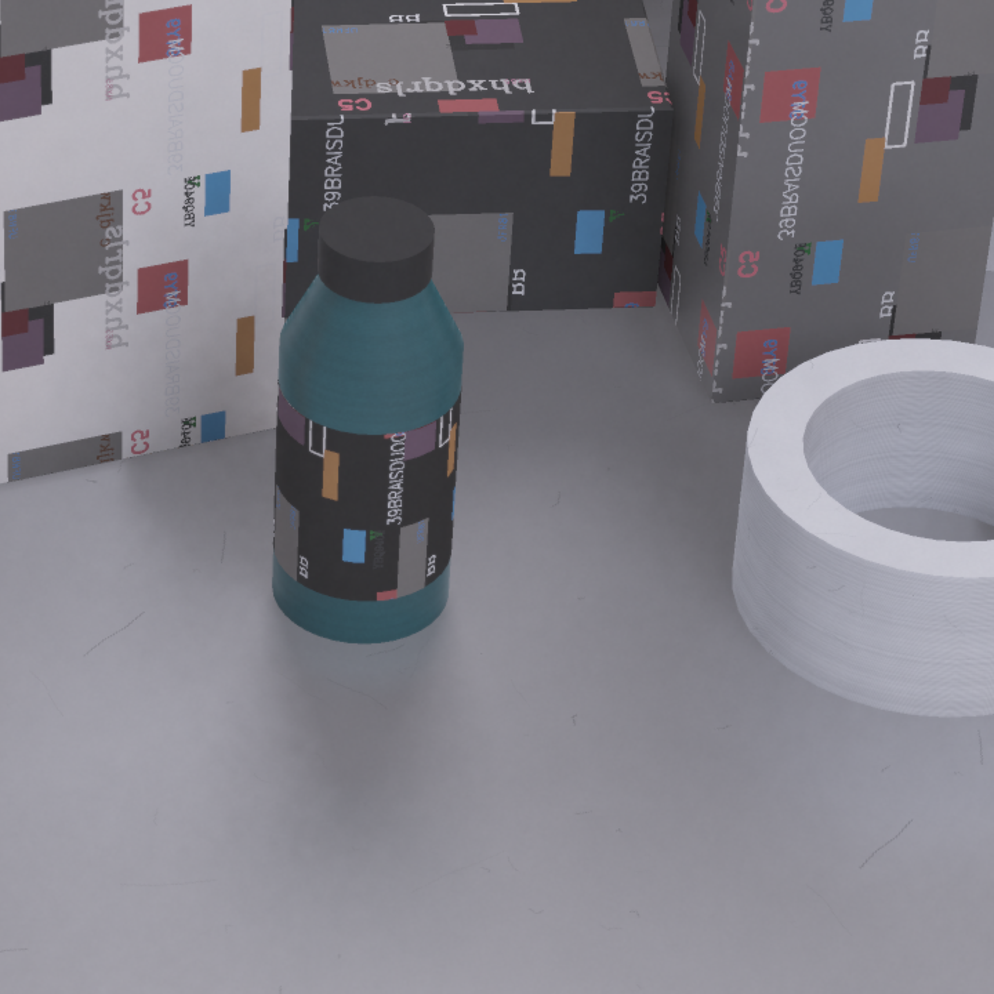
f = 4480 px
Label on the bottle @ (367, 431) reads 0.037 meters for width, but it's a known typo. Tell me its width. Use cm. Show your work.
Distance ≈ 118.4 cm
Edges: (276, 416), (458, 423)
Apparent size = √((458 - 276)² + (423 - 416)²) = 182 px
Physical size = distance × apparent size / focal length = 118.4 × 182 / 4480 = 4.8 cm
